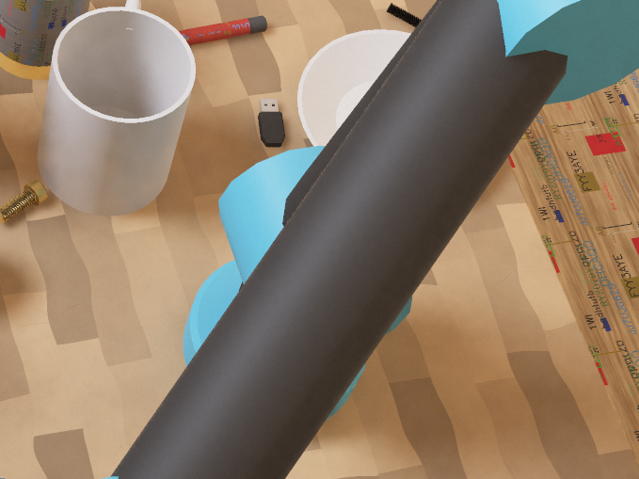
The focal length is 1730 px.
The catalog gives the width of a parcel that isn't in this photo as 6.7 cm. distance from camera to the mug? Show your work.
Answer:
Real span ≈ 8.5 cm
Edge pixels: (47, 88), (181, 122)
Span in the image = √((181 - 47)² + (122 - 88)²) = 138 px
Depth = focal length × real span / span in the image = 1730 × 8.5 / 138 = 106.6 cm
